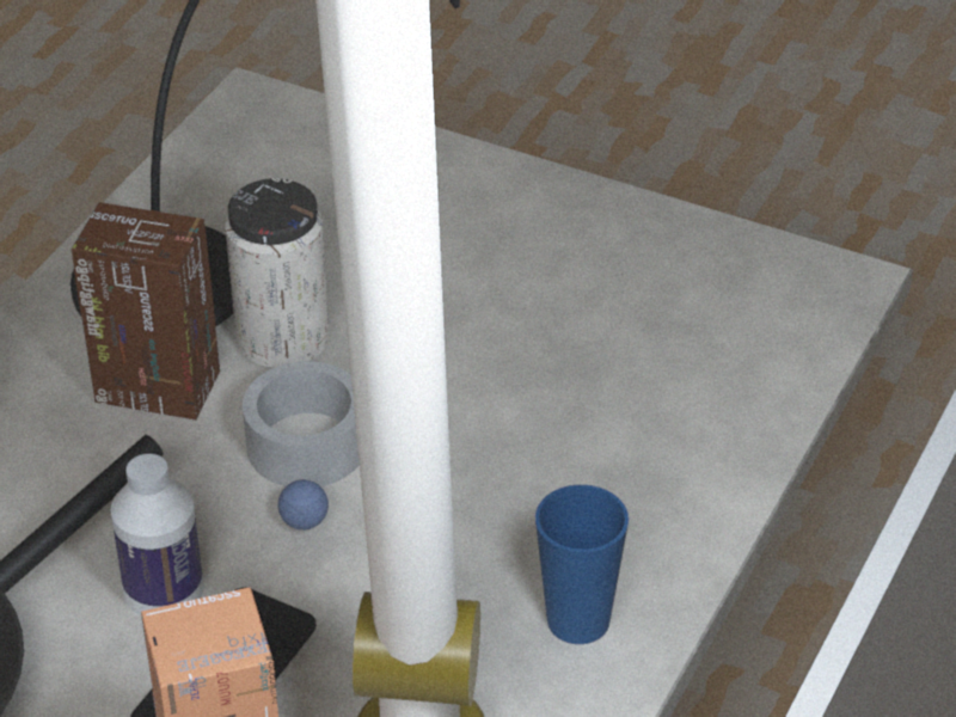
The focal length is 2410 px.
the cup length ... 0.12m.
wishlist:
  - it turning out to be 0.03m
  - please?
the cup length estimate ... 0.12m.
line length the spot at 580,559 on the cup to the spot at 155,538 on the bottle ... 0.31m.
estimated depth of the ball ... 1.87m.
